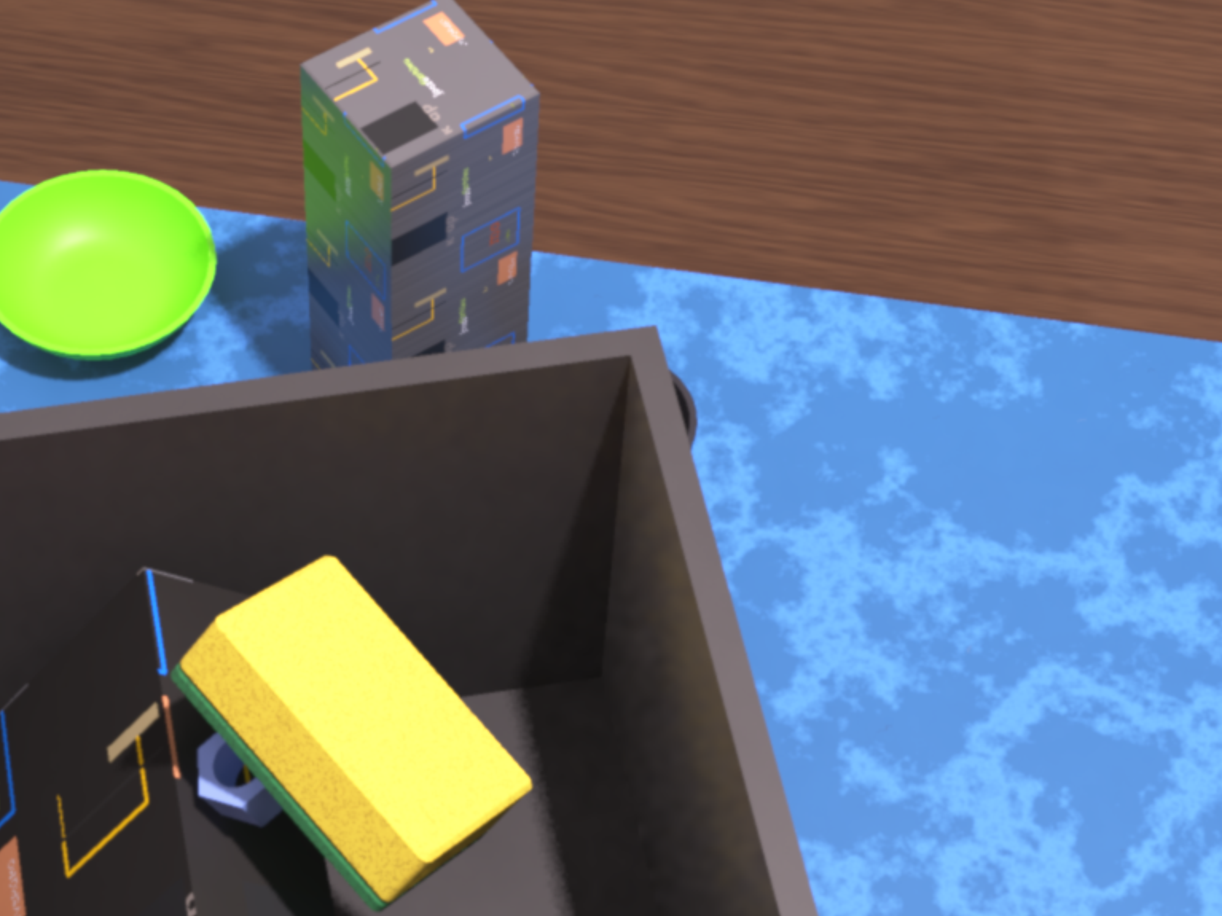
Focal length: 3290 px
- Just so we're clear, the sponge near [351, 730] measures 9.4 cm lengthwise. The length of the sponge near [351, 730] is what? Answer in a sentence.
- The span of the sponge near [351, 730] along its longest direction is 9.4 cm.
